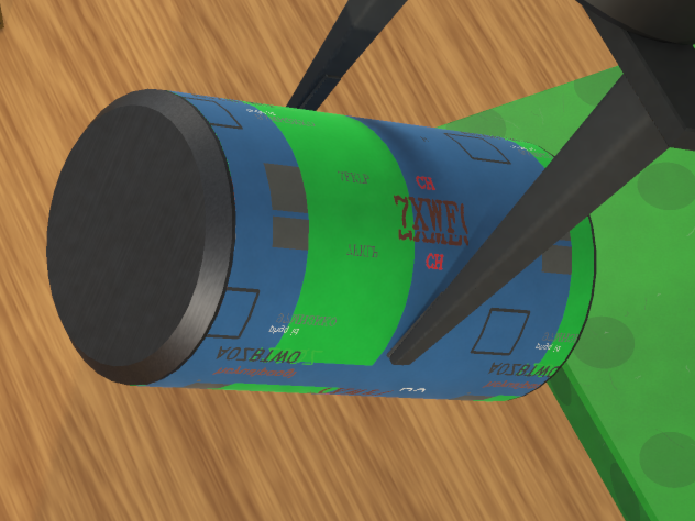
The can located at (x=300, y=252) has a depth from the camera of 58.1 cm.
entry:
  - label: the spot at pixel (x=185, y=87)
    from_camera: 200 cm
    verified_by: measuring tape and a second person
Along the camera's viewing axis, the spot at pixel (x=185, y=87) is 200 cm out.
